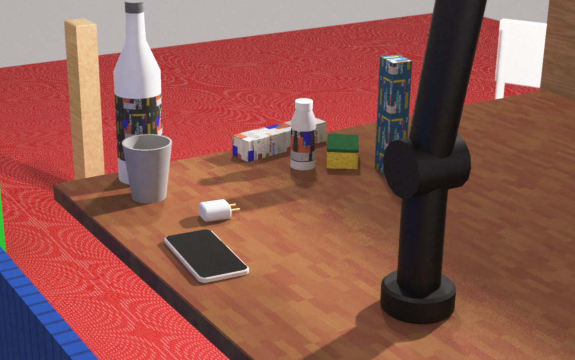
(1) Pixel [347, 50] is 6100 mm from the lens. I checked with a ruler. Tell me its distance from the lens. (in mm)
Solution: 6100 mm
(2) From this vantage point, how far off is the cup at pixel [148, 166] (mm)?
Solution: 1482 mm
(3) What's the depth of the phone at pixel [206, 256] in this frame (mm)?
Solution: 1323 mm
